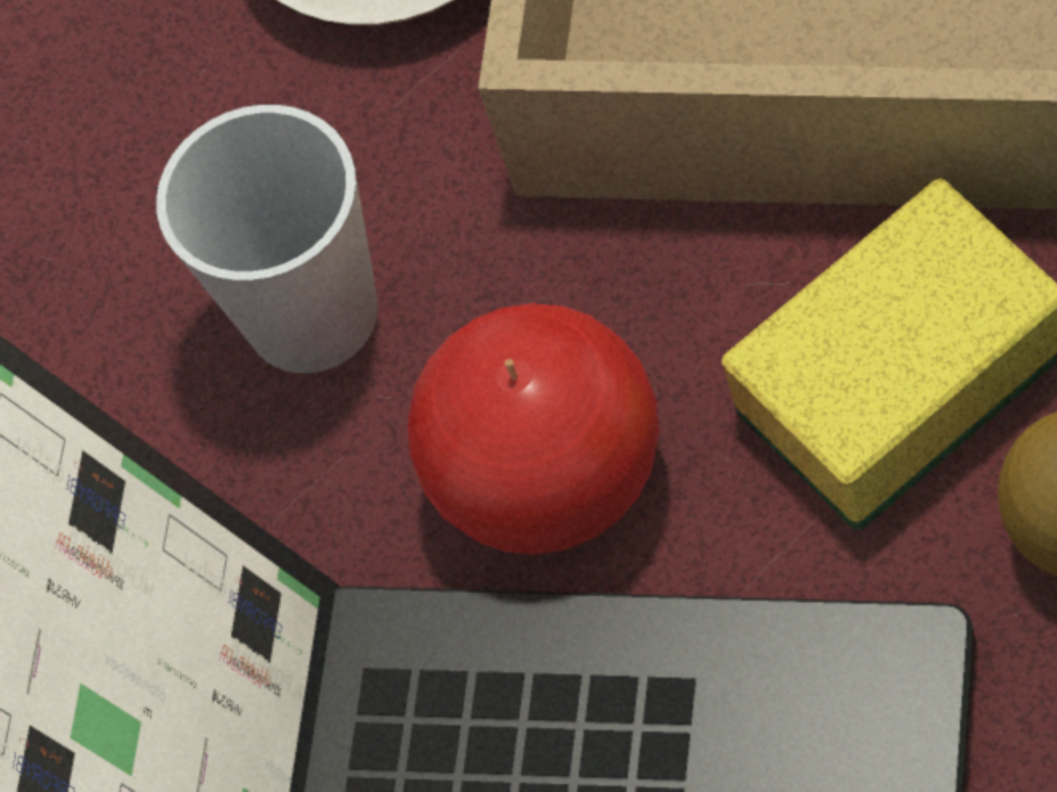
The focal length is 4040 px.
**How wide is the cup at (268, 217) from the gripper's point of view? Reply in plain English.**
The width of the cup at (268, 217) is 0.06 metres.

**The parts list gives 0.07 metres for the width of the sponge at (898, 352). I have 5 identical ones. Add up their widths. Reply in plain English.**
That would be 0.35 metres.

